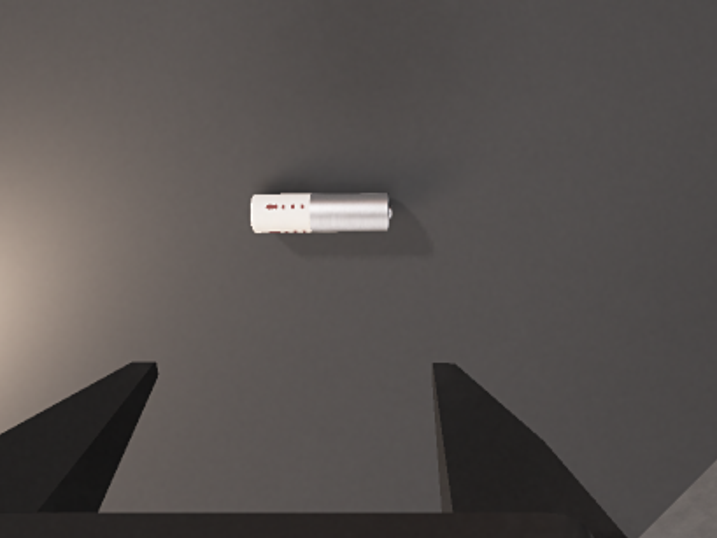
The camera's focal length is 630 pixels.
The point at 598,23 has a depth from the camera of 200 millimeters.
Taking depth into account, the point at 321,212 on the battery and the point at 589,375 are 146 millimeters apart.
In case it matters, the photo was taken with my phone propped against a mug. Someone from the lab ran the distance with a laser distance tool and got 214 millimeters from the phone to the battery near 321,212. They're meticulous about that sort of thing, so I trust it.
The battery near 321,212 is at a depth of 214 millimeters.
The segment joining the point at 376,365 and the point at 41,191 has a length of 142 millimeters.
